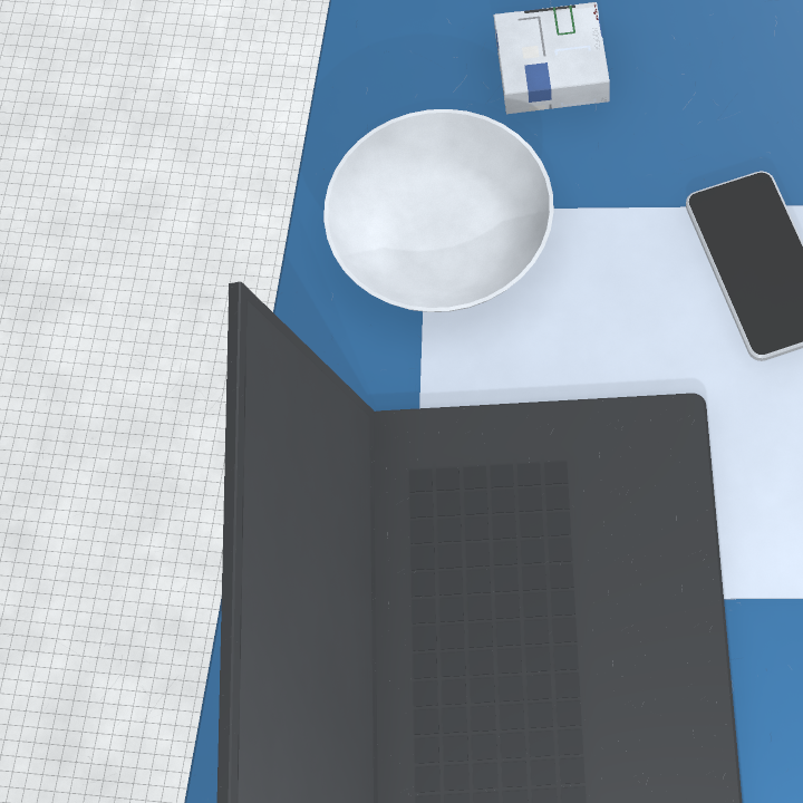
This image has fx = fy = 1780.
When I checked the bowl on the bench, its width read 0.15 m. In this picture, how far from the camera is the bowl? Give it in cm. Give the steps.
True span = 15.0 cm, as given
Edges: (325, 210), (552, 210)
Span in the image = 552 - 325 = 227 px
Distance from the camera = focal length * true span / span in the image = 1780 * 15.0 / 227 = 117.6 cm
